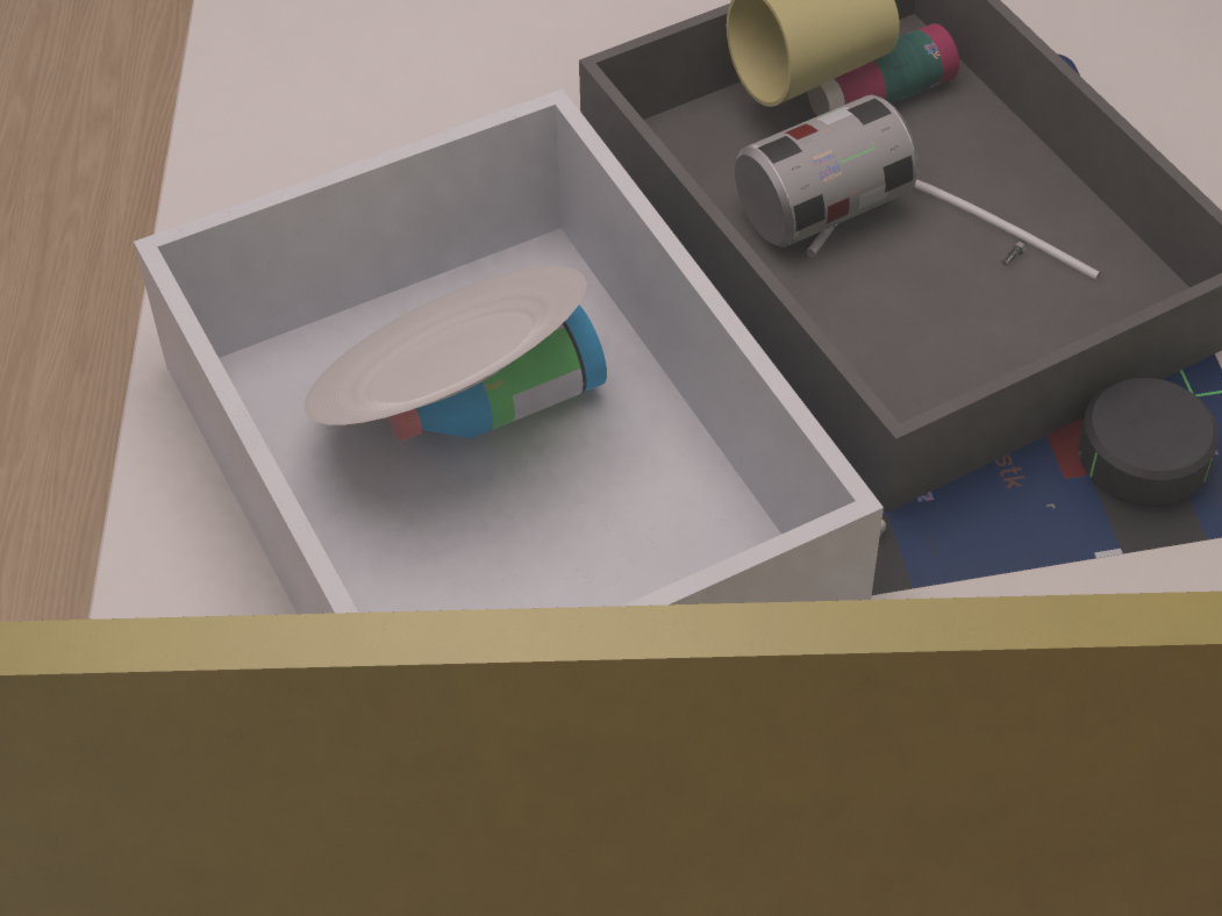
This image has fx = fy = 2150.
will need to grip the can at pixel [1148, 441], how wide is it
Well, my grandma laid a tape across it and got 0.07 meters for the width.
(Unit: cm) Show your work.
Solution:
Physical size: about 7.0 cm, as given
There's nothing to calculate: the width is 7.0 cm.
